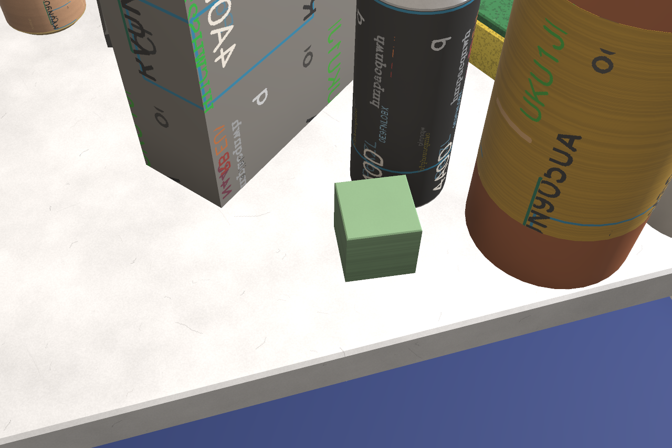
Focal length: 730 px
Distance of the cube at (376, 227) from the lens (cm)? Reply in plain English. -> It's 34 centimetres away.
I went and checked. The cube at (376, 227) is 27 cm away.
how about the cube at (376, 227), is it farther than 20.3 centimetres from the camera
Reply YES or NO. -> YES
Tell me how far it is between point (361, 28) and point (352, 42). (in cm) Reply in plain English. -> I get 9.5 centimetres.
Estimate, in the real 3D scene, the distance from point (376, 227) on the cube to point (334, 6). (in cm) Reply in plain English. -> I get 10.5 centimetres.
